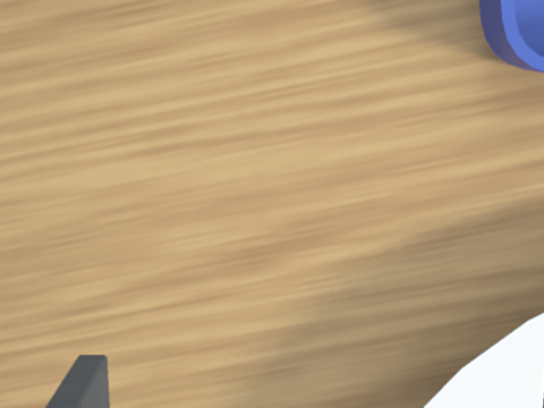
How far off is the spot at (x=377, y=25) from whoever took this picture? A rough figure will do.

I'd estimate 22 centimeters.

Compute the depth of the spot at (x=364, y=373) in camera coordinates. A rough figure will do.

Around 24 centimeters.

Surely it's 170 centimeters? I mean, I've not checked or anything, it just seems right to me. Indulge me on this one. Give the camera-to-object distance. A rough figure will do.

I'd estimate 24 centimeters.

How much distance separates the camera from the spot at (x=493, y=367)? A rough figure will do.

It's about 22 centimeters away.

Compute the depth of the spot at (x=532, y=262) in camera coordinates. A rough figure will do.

Estimated at 23 centimeters.

